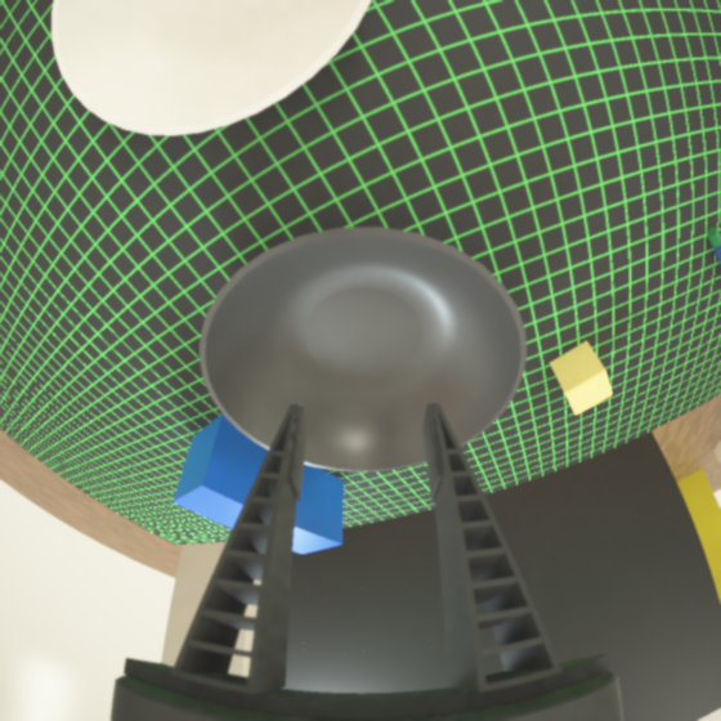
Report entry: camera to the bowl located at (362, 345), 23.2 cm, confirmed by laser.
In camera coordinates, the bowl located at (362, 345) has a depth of 23.2 cm.
